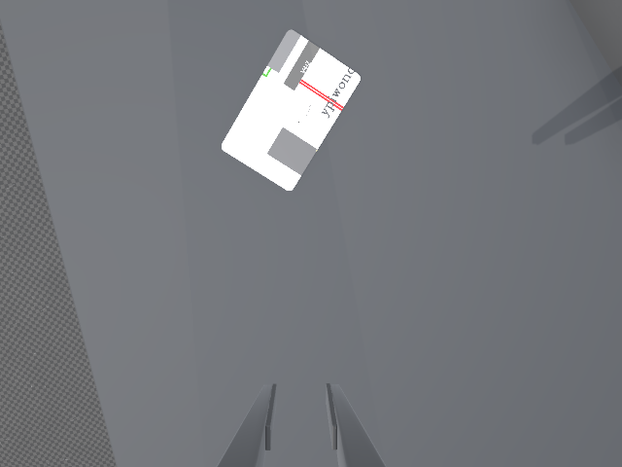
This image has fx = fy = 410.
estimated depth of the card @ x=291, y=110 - 0.262 m.
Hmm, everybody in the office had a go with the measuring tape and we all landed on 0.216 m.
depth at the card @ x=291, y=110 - 0.216 m.
